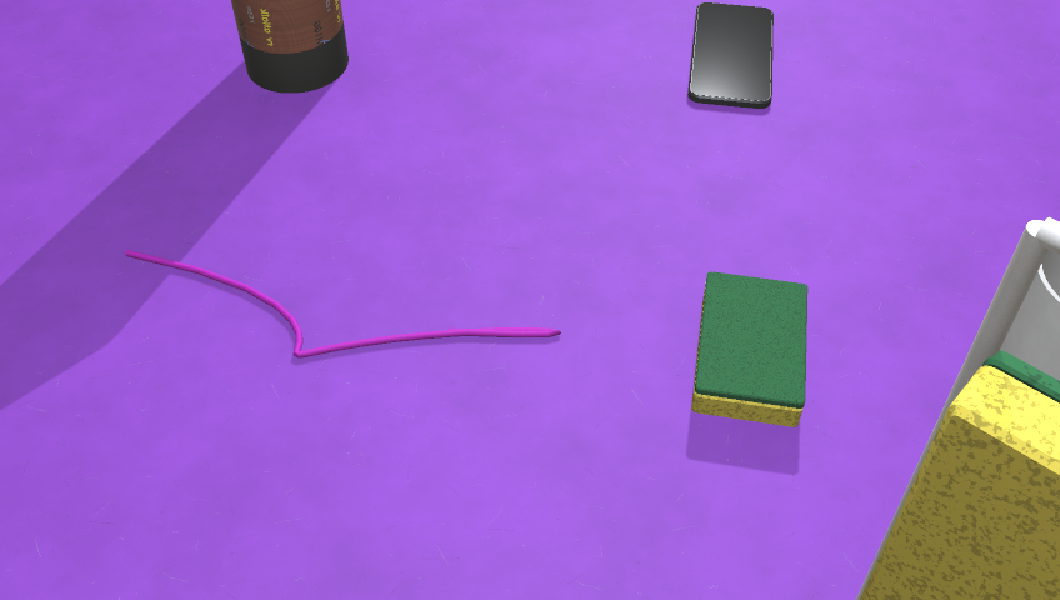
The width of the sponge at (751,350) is 2.7 inches.
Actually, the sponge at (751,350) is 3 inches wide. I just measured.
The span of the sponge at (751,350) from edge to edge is 3 inches.
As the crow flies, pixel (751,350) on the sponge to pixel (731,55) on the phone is 15.6 inches.
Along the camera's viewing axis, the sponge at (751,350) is 31.8 inches out.
